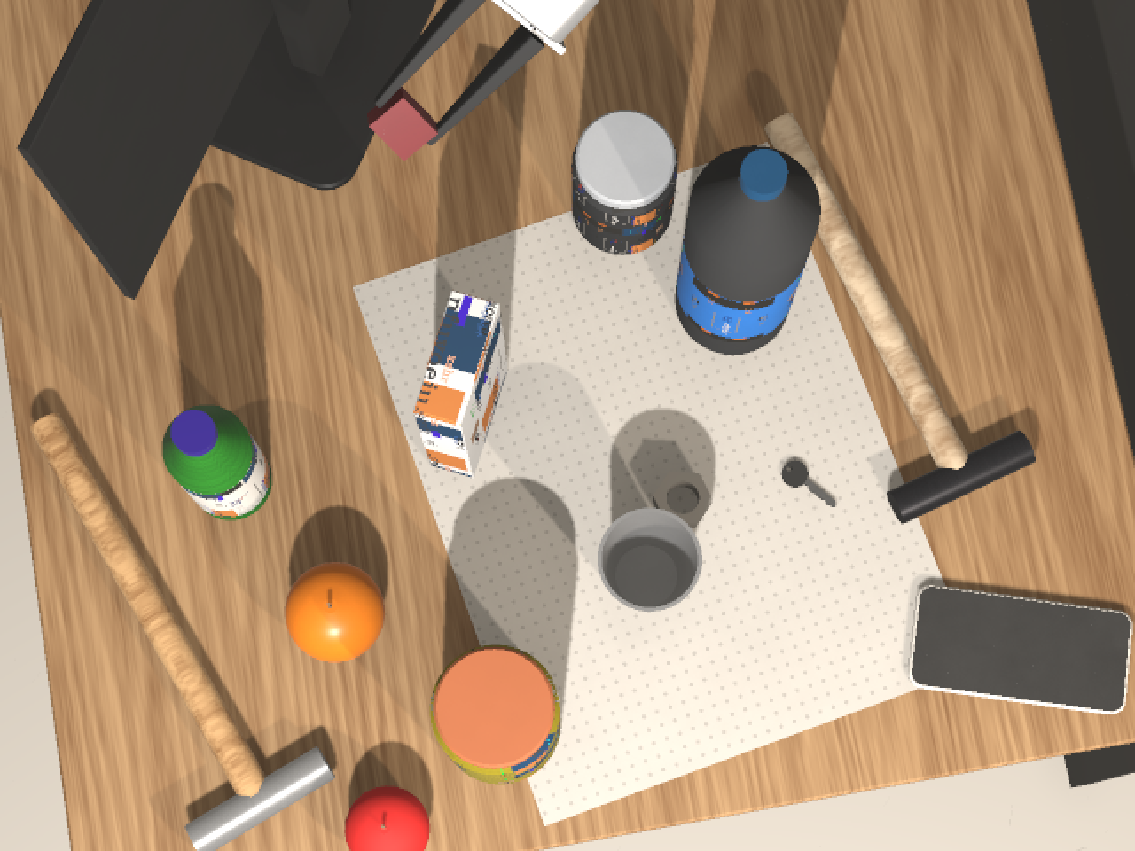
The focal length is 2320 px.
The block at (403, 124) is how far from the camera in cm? 157 centimetres
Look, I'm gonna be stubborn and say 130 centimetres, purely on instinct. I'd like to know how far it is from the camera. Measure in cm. 157 centimetres
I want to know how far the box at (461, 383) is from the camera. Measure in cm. 156 centimetres
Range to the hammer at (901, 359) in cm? 174 centimetres
